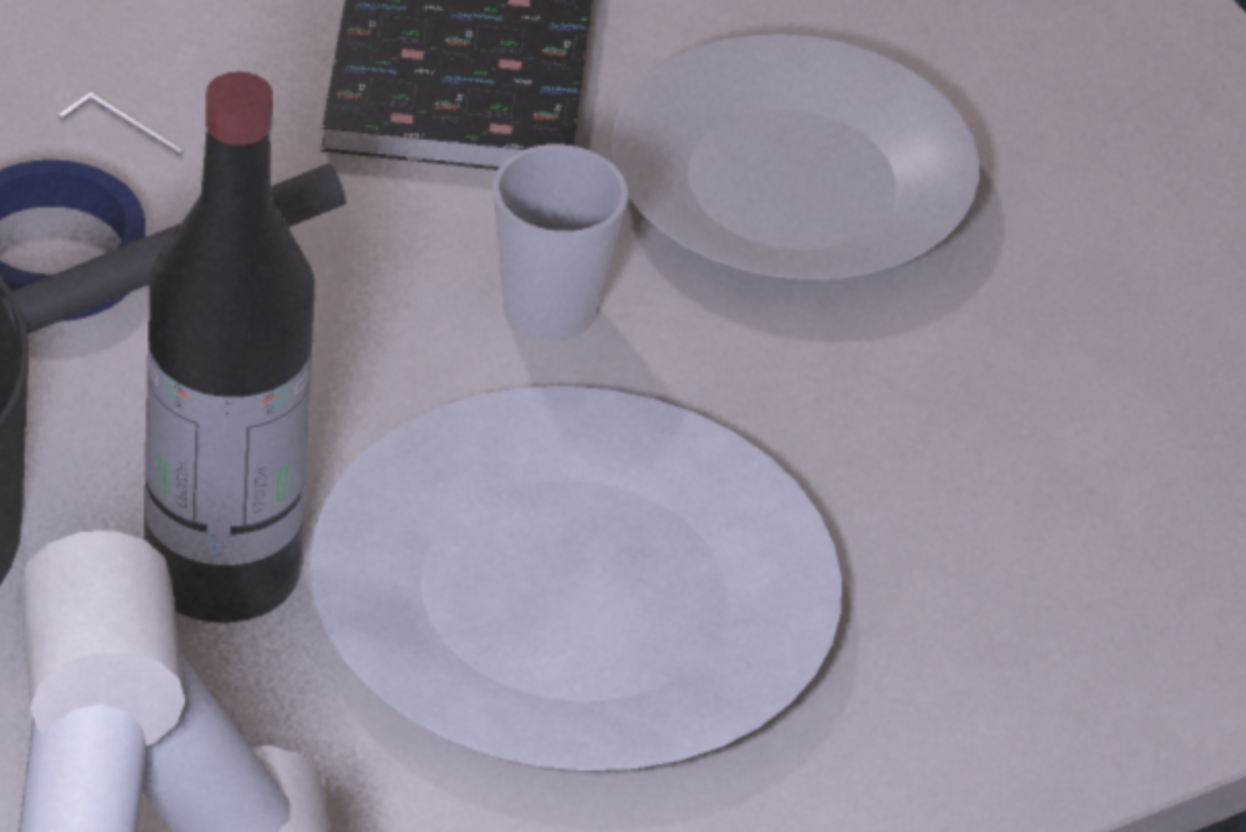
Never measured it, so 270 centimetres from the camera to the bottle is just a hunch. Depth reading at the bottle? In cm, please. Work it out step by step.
Physical span: about 7.4 cm
Opposite edges: (148, 343), (310, 351)
Span in pixels = sqrt((310 - 148)^2 + (351 - 343)^2) = 162 px
Focal length: about 5520 px
Distance from the camera = focal length * physical span / span in pixels = 5520 * 7.4 / 162 = 252.1 cm
